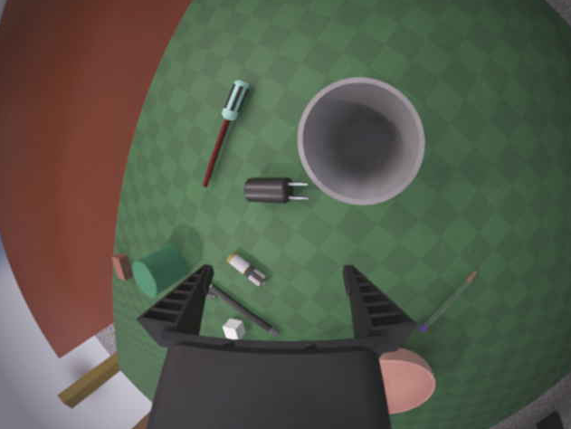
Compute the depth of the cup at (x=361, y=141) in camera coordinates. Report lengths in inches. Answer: 7.6 in.
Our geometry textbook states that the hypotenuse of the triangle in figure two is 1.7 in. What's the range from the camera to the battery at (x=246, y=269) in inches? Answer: 10.5 in.
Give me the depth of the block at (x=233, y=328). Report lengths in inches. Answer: 11.6 in.
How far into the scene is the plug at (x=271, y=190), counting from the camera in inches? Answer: 8.4 in.
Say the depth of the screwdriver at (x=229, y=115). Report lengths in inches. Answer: 8.7 in.
